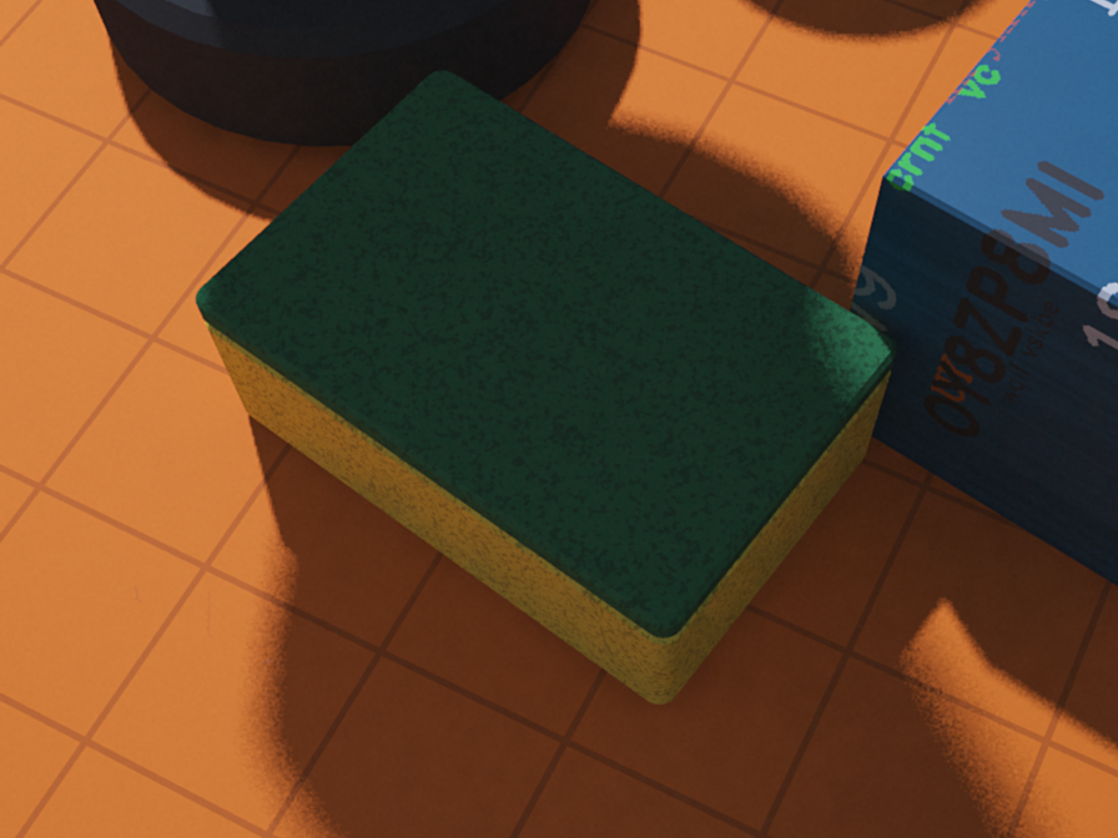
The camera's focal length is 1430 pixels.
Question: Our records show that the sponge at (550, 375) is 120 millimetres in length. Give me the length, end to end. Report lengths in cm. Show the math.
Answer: Real size ≈ 12.0 cm, as given
There's nothing to calculate: the length is 12.0 cm.
